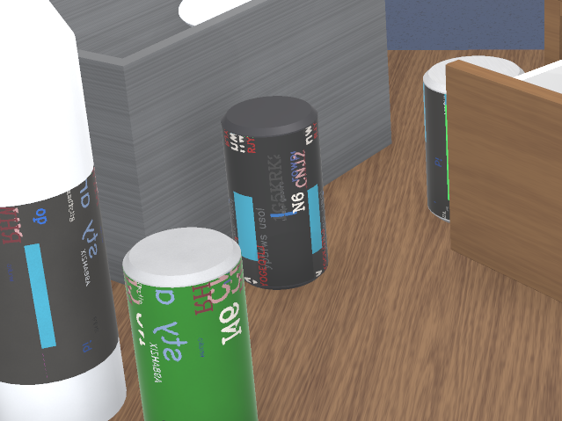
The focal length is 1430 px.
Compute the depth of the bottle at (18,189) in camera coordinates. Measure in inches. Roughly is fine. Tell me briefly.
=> I'd say 31 inches.
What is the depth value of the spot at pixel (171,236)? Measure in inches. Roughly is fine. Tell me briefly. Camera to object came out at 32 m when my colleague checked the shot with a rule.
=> About 32 inches, going by the photo. Is 32 m a typo?
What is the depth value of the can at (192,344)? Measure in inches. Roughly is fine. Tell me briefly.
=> Somewhere near 31 inches.
